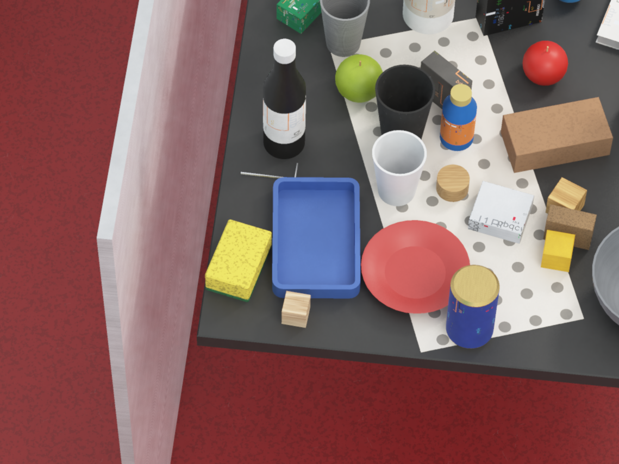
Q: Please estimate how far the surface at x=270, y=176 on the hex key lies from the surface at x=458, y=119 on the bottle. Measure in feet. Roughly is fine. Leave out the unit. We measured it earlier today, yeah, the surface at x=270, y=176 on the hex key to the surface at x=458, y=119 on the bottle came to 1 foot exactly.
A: 1
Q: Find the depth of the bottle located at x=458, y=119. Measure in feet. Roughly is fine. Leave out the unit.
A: 13
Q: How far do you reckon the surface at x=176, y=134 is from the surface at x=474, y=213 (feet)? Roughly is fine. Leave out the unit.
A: 2
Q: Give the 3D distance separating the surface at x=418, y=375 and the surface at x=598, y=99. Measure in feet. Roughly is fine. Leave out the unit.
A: 4
